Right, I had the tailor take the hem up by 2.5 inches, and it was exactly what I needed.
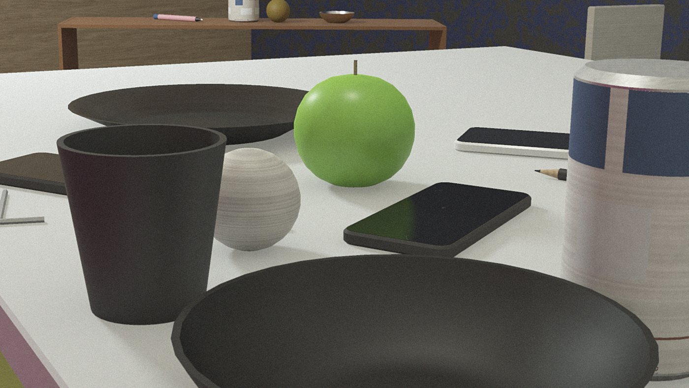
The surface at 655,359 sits 13.6 inches from the camera.
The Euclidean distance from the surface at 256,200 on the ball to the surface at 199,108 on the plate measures 18.1 inches.
